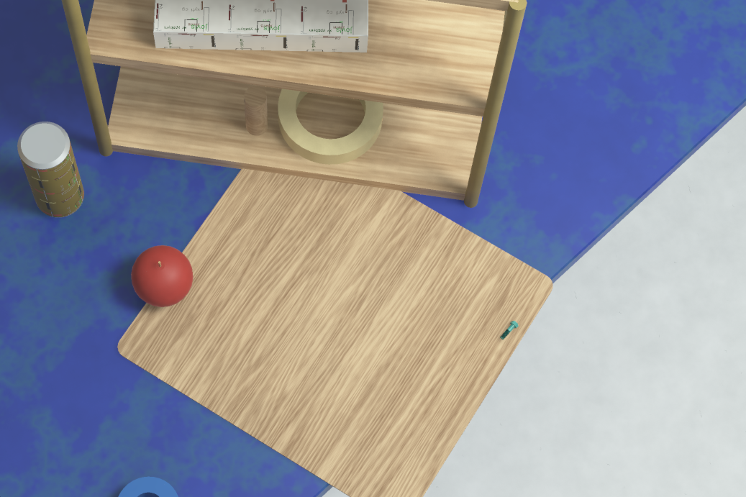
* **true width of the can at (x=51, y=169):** 0.05 m
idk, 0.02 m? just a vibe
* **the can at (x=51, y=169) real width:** 0.05 m
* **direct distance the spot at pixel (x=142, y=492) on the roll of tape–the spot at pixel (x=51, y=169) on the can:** 0.34 m
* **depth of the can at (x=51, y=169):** 1.75 m
